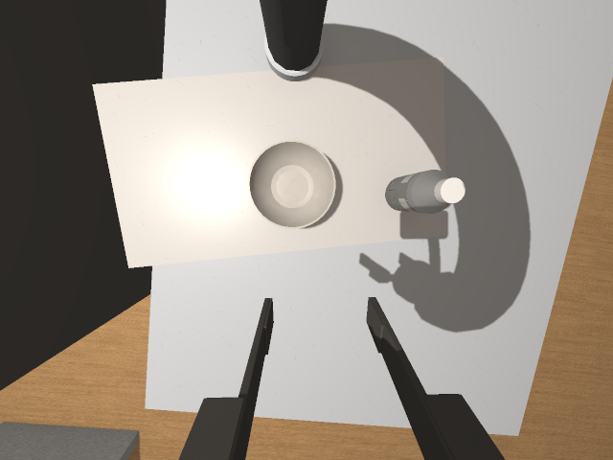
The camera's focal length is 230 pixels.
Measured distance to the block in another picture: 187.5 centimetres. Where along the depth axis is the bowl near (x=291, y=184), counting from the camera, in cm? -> About 39.6 centimetres.
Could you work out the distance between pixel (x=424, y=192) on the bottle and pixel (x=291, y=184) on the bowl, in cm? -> About 20.3 centimetres.
